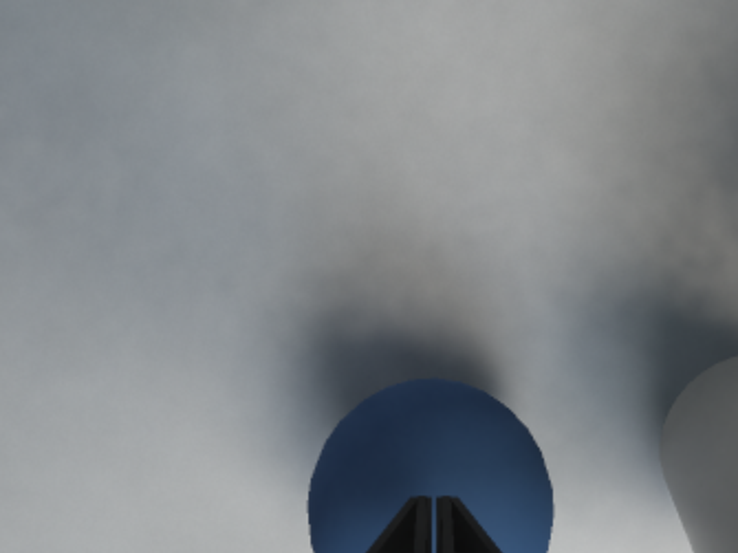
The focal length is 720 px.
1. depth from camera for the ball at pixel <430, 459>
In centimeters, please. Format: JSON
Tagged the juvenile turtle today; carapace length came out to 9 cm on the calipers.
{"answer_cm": 14.5}
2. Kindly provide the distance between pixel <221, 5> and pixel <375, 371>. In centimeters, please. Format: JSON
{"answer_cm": 10.1}
